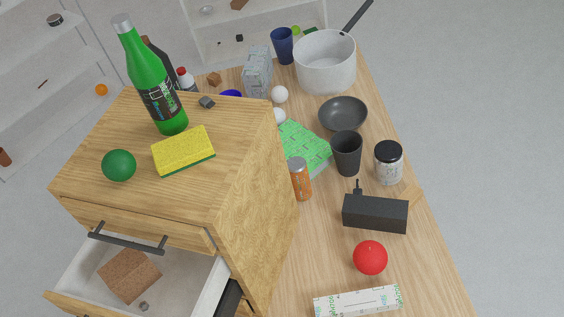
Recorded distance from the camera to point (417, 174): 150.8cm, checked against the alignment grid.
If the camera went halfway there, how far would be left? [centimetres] 75.4cm
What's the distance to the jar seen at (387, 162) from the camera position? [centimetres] approximately 80.4cm
